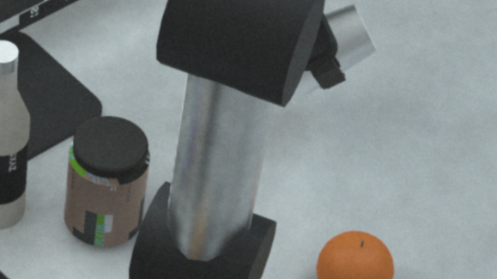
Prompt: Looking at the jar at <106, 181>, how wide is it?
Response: It measures about 0.08 m.

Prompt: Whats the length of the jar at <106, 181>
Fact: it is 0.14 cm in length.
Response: I think there's been a mix-up: it looks like 0.14 m, not 0.14 cm.

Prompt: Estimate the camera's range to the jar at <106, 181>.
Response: Approximately 1.79 m.

